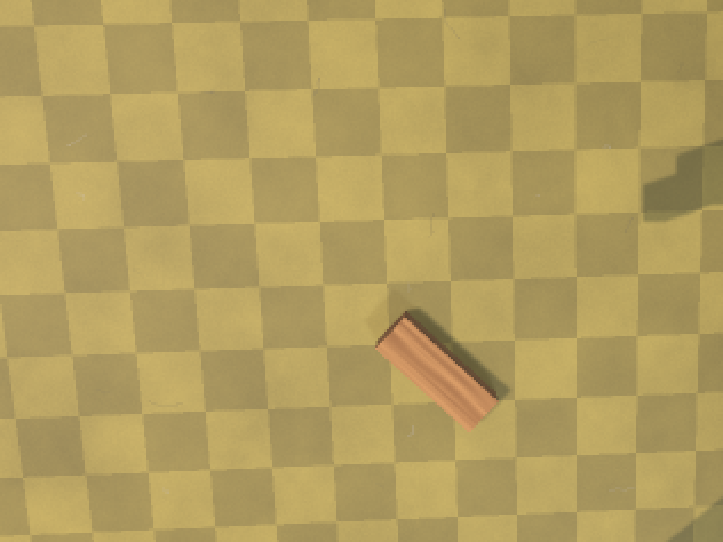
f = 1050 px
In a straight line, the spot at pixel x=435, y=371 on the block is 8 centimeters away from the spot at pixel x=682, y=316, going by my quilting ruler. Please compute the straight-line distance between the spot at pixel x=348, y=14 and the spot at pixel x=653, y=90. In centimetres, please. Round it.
9

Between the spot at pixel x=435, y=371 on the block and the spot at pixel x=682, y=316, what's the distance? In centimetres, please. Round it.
8

